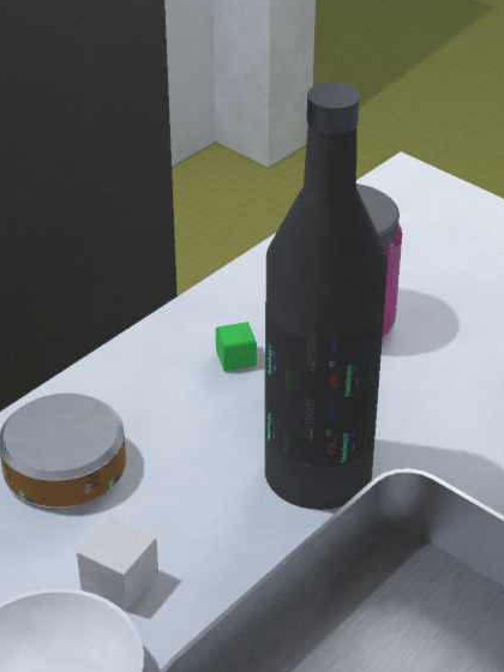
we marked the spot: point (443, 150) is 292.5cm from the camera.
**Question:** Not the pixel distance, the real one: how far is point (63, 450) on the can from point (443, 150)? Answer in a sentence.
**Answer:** From point (63, 450) on the can to point (443, 150) it is 205.5cm.

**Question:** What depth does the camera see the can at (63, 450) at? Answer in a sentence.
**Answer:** The range from the camera to the can at (63, 450) is 99.7cm.

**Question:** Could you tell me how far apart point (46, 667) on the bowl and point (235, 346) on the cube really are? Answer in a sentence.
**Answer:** Measured point to point, point (46, 667) on the bowl and point (235, 346) on the cube are 31cm apart.

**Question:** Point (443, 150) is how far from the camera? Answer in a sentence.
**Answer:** Relative to the camera, point (443, 150) sits at a depth of 292.5cm.

